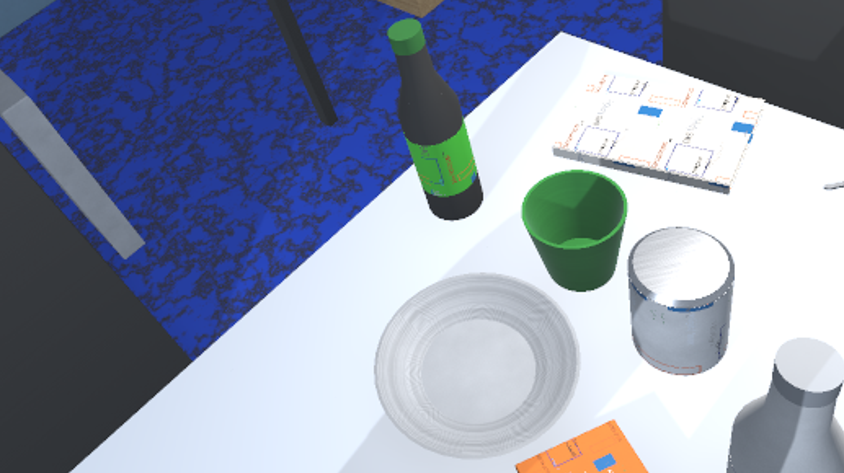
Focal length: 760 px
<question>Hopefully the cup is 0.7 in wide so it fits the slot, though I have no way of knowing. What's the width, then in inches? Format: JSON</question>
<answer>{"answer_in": 3.4}</answer>
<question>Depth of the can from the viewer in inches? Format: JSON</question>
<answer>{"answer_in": 21.6}</answer>
